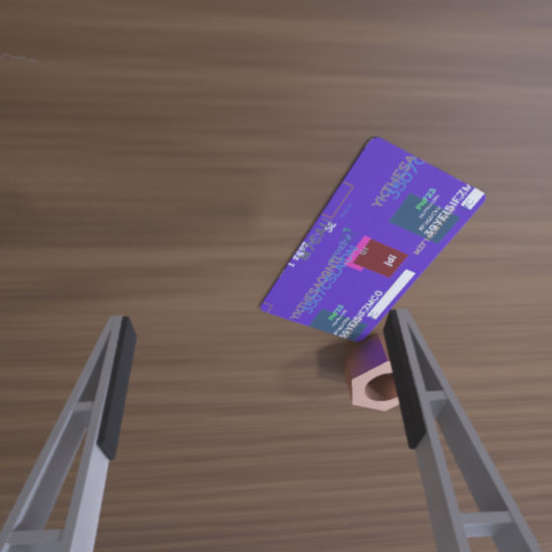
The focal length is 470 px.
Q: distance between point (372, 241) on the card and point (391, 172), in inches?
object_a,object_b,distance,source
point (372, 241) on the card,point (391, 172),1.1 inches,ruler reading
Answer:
1.1 inches
